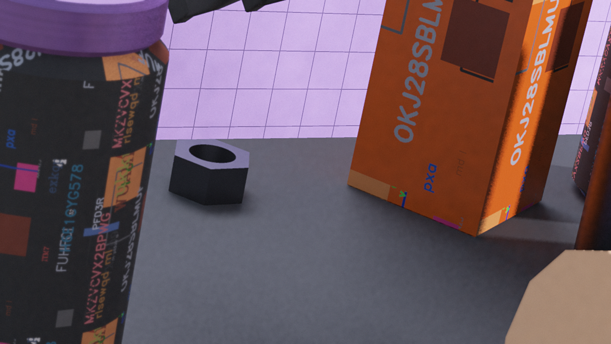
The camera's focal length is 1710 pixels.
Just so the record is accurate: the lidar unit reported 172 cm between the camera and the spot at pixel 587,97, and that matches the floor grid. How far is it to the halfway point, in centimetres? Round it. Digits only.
86
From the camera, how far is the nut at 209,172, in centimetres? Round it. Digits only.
92
